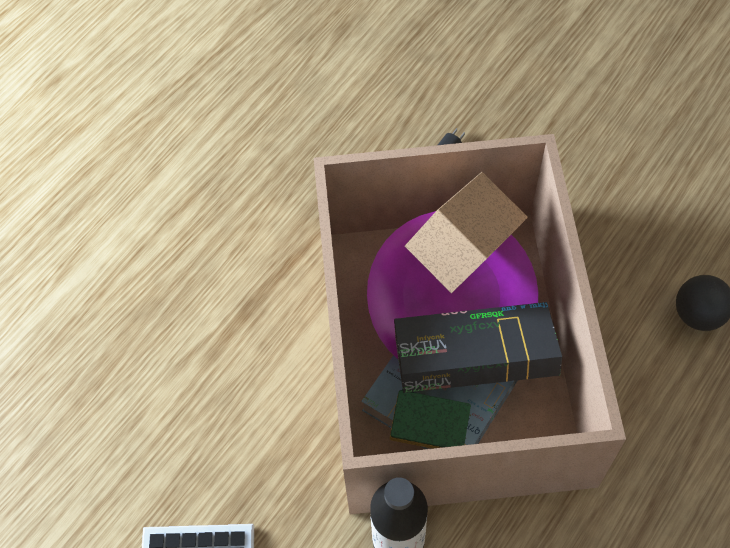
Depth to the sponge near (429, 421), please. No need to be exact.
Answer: Roughly 120 centimetres
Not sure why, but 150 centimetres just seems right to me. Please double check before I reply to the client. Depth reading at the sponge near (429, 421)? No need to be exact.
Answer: Roughly 120 centimetres
